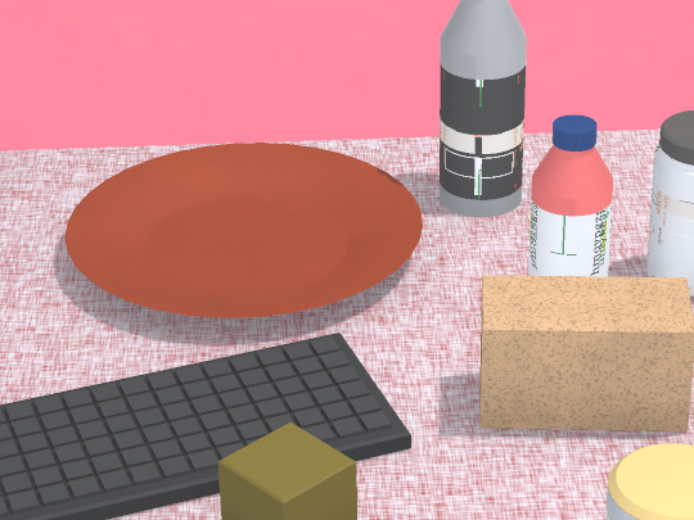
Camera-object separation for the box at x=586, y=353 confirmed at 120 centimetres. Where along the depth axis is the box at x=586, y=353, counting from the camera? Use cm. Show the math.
Depth = 120.0 cm (from the question)
No estimate is needed, so the answer is 120.0 cm.
